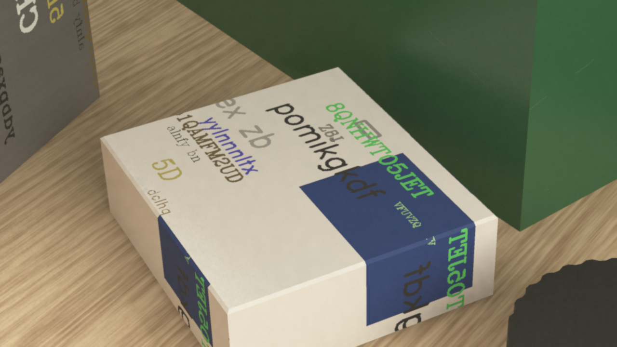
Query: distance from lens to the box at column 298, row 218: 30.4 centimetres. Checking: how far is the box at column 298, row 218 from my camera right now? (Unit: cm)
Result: 30.4 centimetres
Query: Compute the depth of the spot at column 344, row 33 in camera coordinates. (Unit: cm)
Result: About 36.5 centimetres
